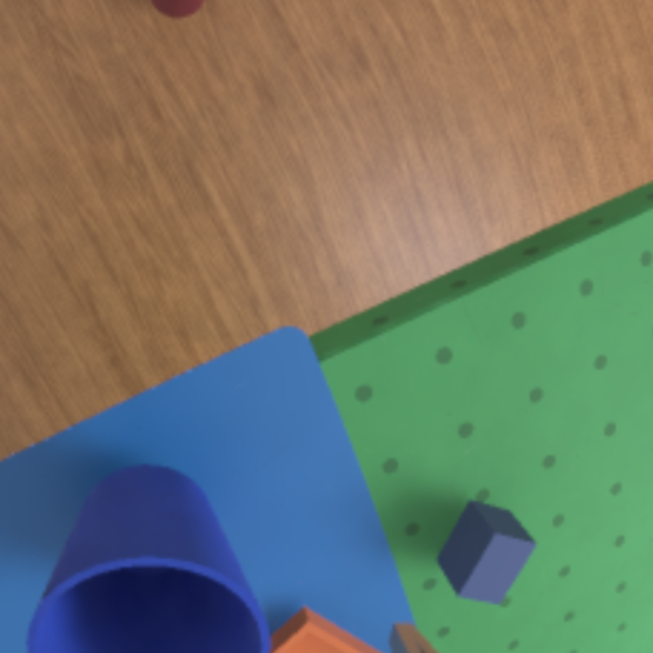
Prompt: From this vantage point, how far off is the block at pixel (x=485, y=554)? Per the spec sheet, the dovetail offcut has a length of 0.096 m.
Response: I'd say 0.288 m.

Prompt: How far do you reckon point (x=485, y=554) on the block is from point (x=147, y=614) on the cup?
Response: Just about 0.155 m.

